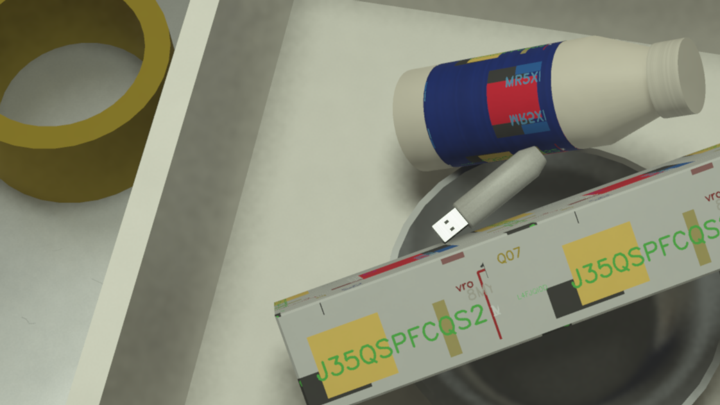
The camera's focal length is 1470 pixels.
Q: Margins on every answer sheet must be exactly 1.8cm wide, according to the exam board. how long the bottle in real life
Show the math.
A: Distance from the camera ~ 59.5 cm
Endpoints: (395, 127), (703, 72)
Apparent span = sqrt((703 - 395)**2 + (127 - 72)**2) = 313 px
Real span = distance from the camera * apparent span / focal length = 59.5 * 313 / 1470 = 12.7 cm
